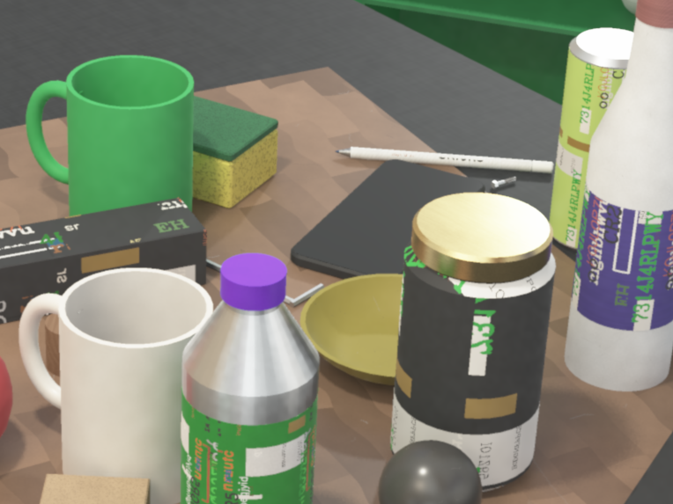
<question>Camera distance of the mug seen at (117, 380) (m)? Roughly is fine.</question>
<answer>0.99</answer>
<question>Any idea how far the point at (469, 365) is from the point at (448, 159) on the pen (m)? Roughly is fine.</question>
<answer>0.38</answer>
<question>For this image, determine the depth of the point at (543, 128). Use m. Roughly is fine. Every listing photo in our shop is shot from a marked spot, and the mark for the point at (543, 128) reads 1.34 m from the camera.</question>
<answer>1.34</answer>
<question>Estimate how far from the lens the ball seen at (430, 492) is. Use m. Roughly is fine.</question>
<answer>0.92</answer>
